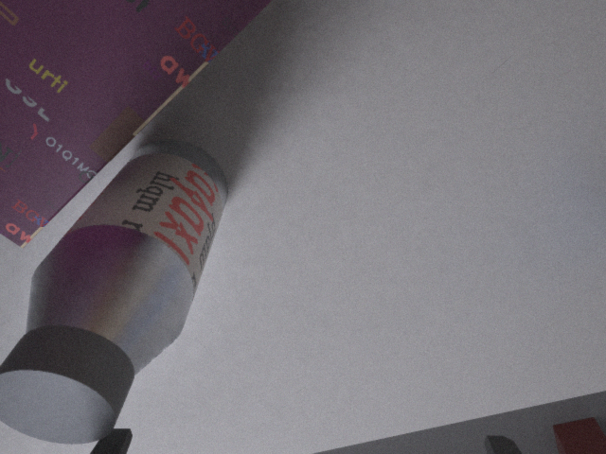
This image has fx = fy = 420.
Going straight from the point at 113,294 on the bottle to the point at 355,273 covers 134 mm.
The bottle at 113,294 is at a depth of 110 mm.
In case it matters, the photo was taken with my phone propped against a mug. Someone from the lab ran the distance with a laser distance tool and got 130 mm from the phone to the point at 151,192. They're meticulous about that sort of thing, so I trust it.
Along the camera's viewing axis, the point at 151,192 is 130 mm out.
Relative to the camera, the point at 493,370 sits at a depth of 238 mm.
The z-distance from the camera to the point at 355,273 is 200 mm.
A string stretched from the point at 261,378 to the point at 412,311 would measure 99 mm.
